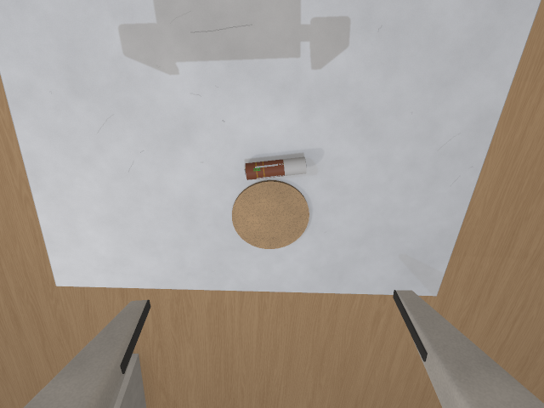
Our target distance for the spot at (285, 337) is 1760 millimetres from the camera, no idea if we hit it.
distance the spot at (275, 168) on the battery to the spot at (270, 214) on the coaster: 65 millimetres.
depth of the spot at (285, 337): 1762 millimetres.
